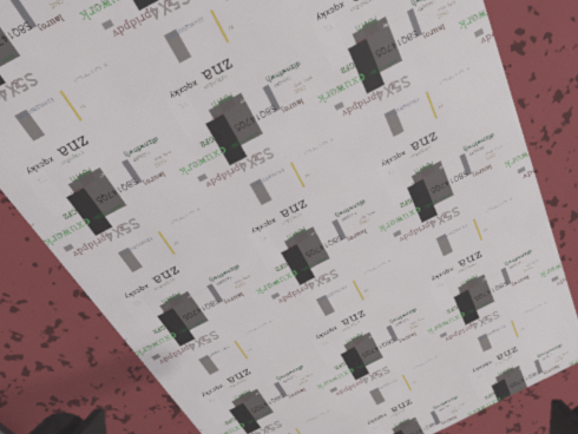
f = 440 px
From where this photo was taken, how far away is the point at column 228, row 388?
9 inches
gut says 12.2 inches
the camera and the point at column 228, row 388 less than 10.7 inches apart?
yes
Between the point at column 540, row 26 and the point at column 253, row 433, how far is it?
9.5 inches
